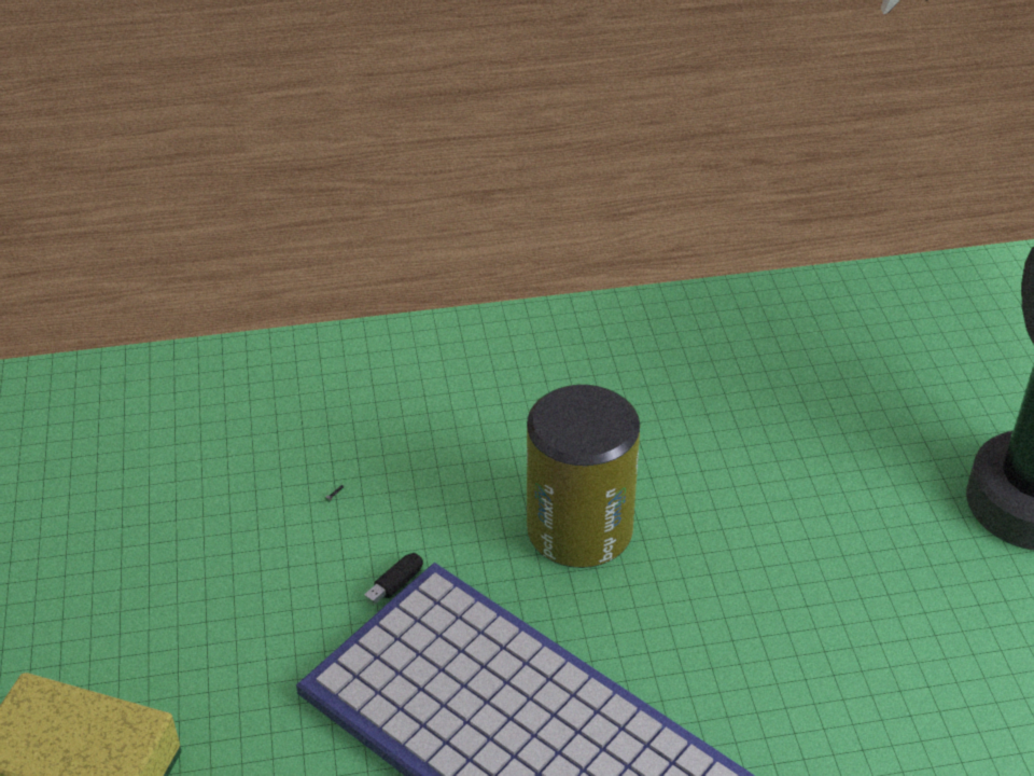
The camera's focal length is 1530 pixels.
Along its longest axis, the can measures 5 in.
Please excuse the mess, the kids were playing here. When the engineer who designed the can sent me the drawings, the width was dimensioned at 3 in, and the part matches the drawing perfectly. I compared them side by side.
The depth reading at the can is 41 in.
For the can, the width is 3 in.
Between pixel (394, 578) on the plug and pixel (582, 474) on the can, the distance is 6 in.
